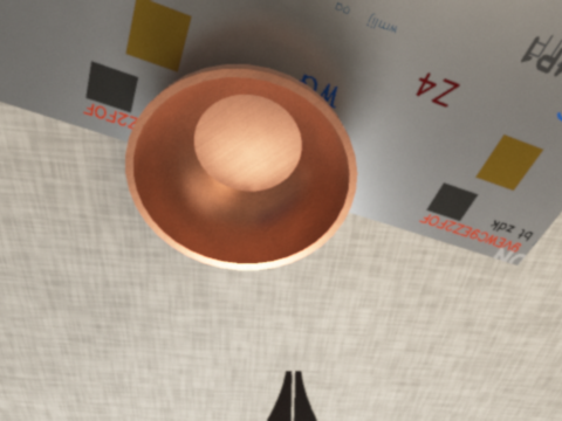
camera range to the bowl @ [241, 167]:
0.229 m
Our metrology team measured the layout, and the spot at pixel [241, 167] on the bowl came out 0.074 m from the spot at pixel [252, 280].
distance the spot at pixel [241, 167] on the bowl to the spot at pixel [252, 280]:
0.074 m
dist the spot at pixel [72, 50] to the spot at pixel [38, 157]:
0.057 m
